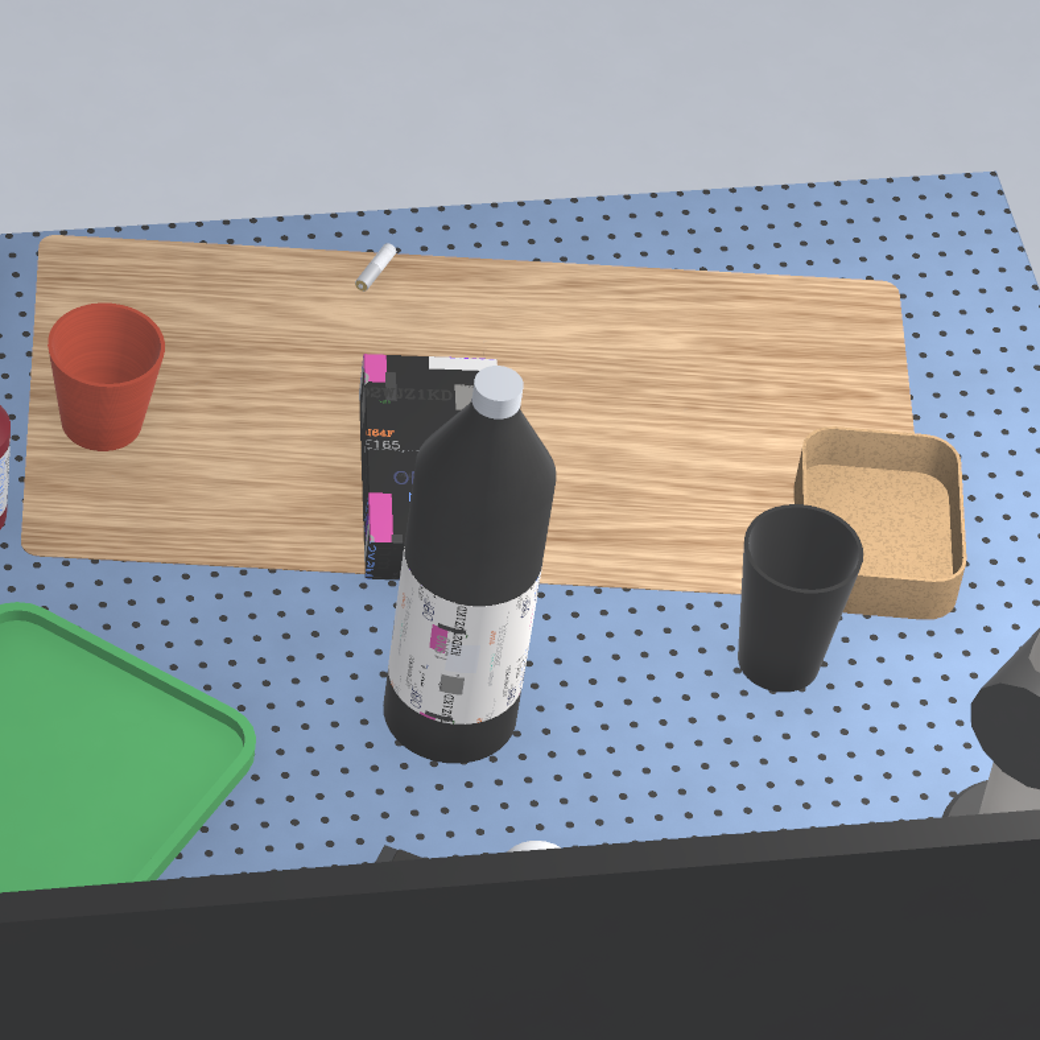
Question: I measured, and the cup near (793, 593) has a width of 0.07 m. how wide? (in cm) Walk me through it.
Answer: Real size = 7.0 cm (your figure)
So the width is 7.0 cm.
